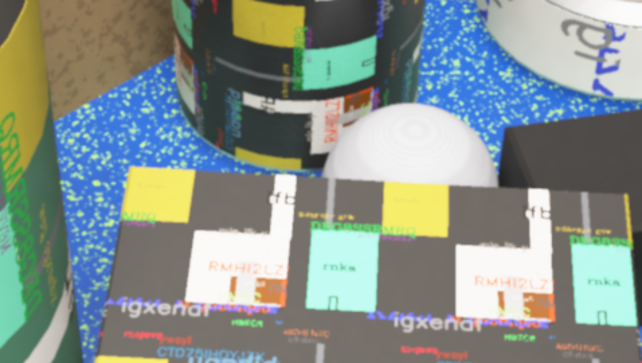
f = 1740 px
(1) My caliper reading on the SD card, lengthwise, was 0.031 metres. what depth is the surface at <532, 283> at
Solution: Around 0.356 metres
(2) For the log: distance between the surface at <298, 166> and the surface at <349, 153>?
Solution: Around 0.043 metres
